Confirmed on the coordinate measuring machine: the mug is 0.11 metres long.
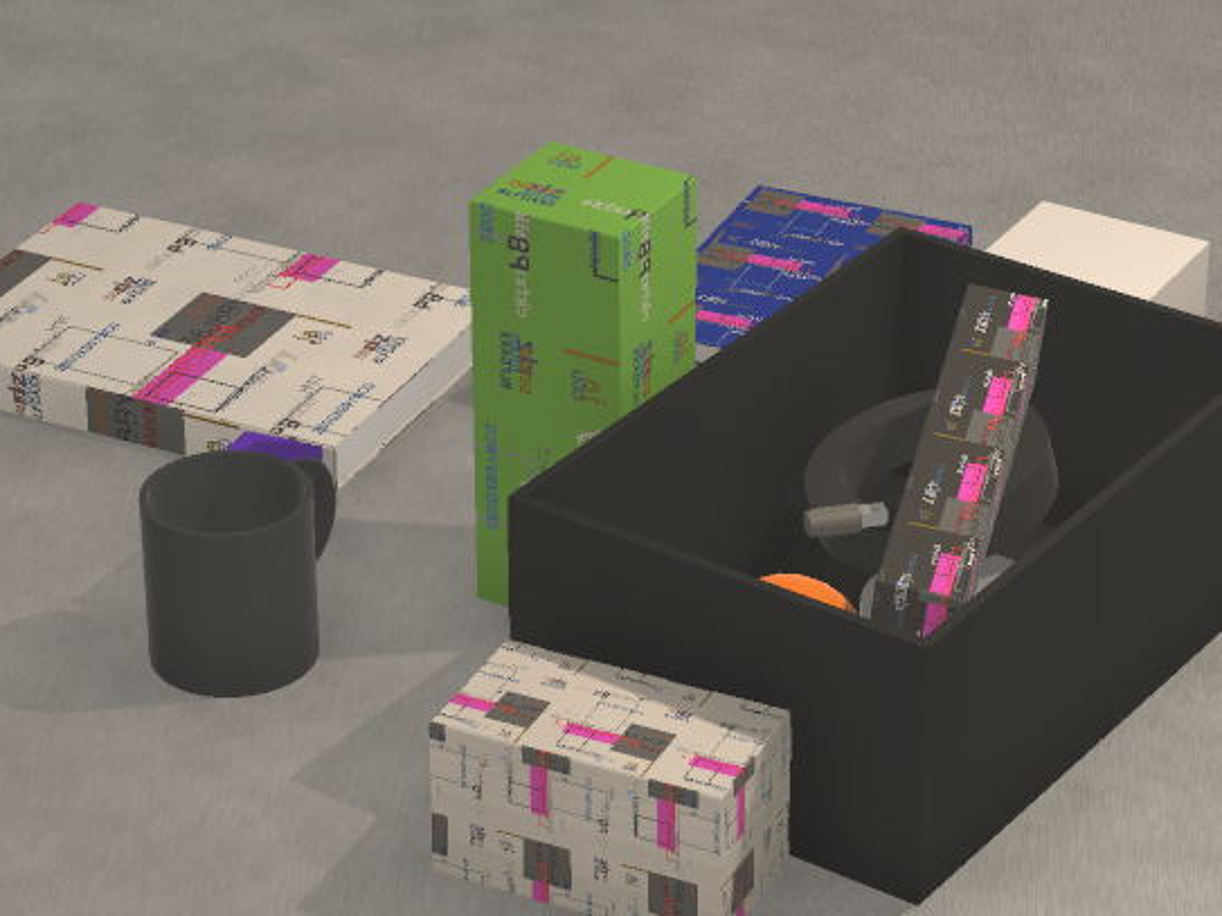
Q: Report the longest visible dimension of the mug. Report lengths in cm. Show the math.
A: Physical size = 11.0 cm (from the question)
Answer: 11.0 cm
